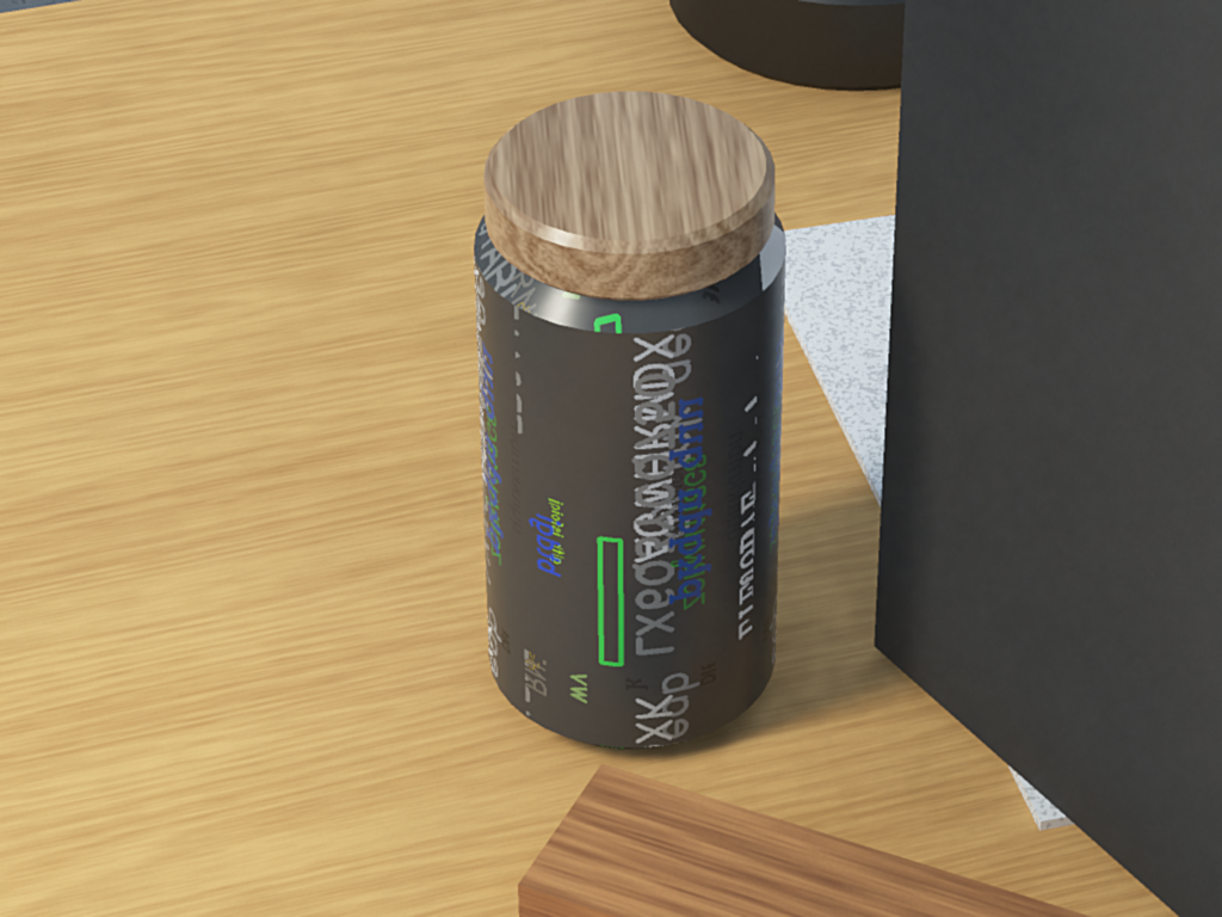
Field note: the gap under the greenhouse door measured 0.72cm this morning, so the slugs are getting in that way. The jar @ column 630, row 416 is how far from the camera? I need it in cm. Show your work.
Actual size ~ 14.9 cm
Edge pixels: (630, 91), (630, 748)
Apparent size = 748 - 91 = 657 px
Focal length ~ 3600 px
Distance from the camera = focal length * actual size / apparent size = 3600 * 14.9 / 657 = 81.6 cm
